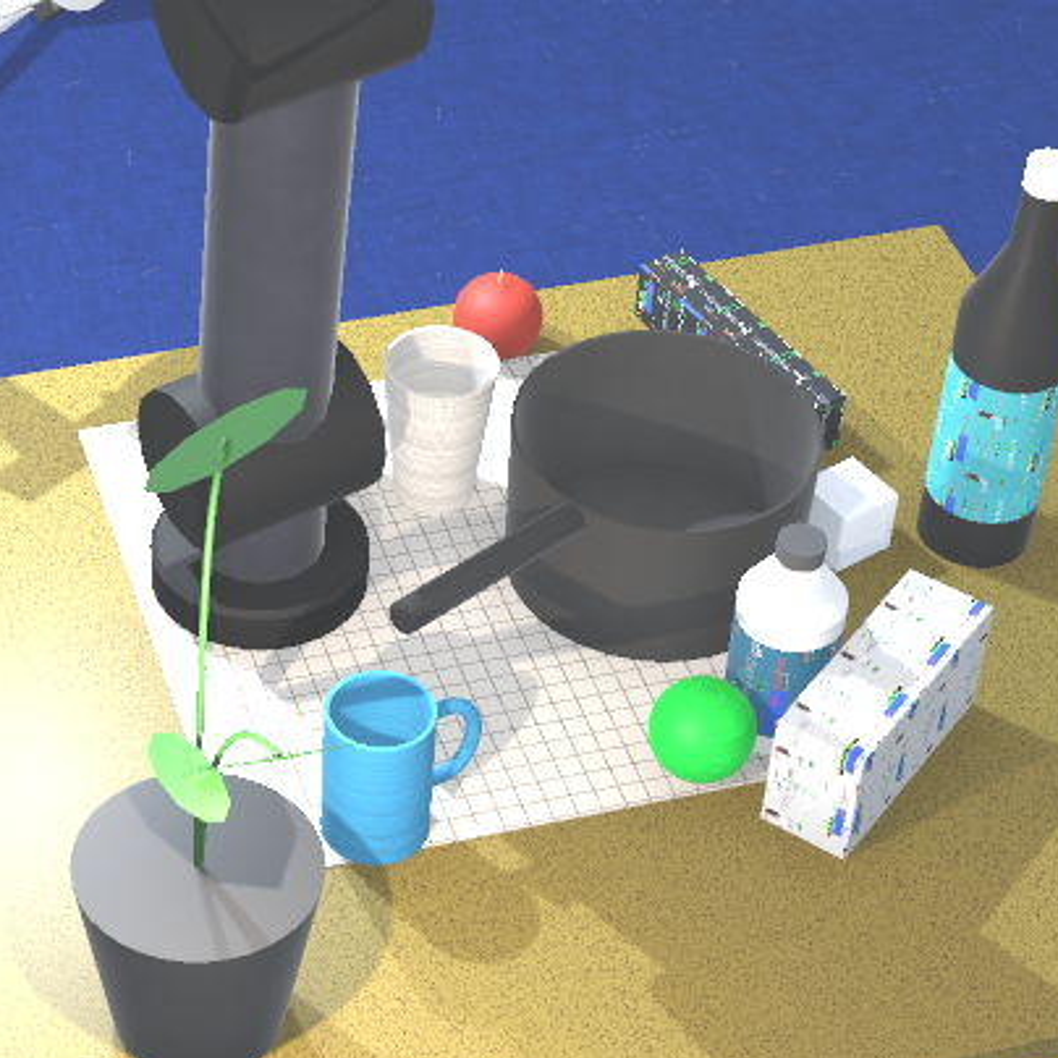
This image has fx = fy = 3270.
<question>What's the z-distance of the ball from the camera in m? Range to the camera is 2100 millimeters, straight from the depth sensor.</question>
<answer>2.1 m</answer>
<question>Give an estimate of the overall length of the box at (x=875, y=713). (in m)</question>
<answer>0.2 m</answer>
